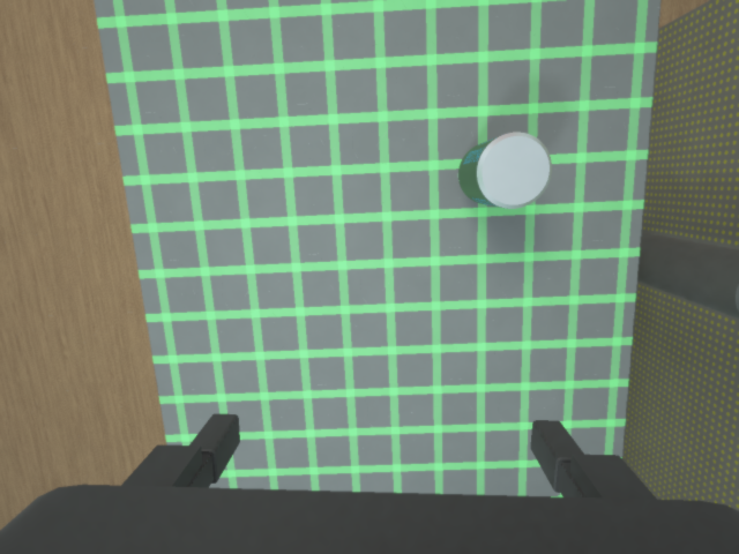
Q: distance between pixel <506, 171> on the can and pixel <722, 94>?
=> 0.682m.
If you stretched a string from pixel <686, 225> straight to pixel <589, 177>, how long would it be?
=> 0.546m.
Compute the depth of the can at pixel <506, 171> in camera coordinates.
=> 0.424m.
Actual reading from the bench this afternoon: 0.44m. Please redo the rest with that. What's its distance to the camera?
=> 0.44m.
